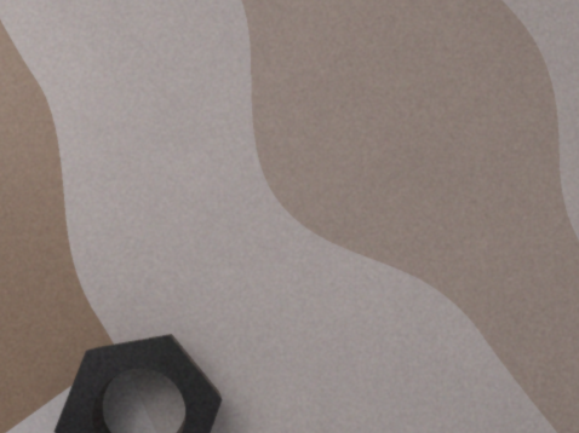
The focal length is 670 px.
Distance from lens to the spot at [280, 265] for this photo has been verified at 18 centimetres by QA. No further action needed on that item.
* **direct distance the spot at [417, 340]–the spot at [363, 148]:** 5 centimetres
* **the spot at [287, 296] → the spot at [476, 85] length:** 8 centimetres
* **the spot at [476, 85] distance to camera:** 20 centimetres
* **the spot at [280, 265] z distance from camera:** 18 centimetres
